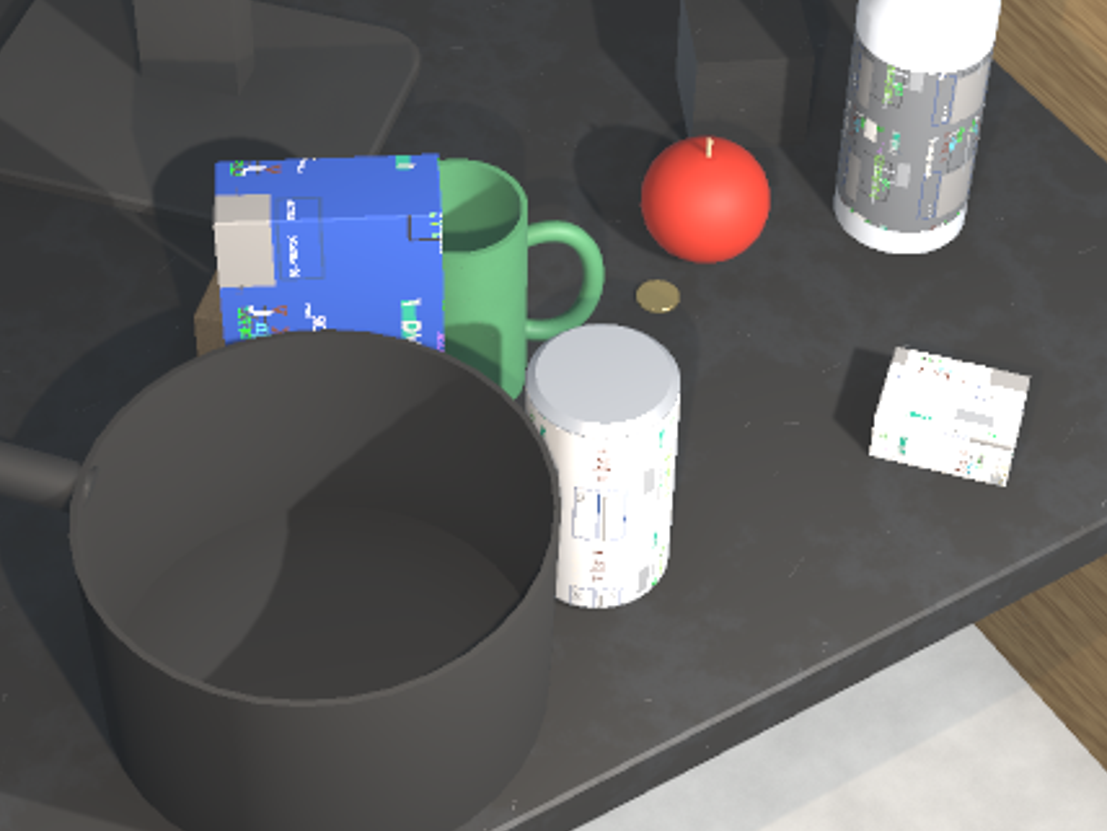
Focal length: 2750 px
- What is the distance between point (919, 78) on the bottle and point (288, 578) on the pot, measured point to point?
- 38 cm.
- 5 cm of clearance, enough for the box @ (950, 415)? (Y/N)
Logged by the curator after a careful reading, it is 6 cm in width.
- N.
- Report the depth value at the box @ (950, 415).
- 119 cm.
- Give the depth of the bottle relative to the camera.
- 123 cm.
